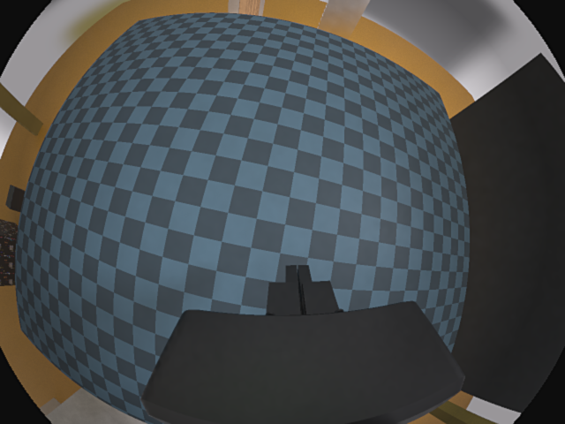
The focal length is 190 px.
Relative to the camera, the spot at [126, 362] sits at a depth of 5.5 inches.
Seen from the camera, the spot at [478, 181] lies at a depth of 14.2 inches.
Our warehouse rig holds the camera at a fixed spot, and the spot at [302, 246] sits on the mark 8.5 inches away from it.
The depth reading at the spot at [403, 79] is 13.5 inches.
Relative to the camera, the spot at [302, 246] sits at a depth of 8.5 inches.
